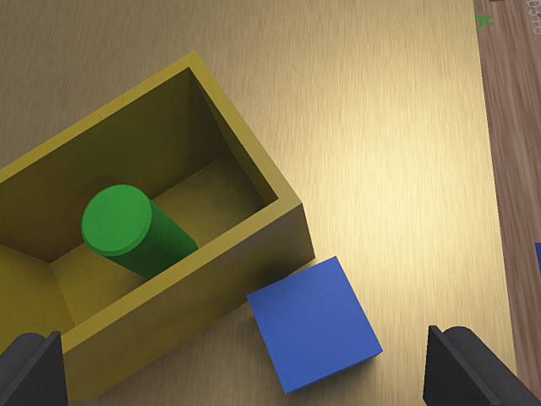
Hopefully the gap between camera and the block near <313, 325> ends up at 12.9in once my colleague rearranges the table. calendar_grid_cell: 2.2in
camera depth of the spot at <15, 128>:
10.6in
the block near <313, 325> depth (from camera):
6.7in
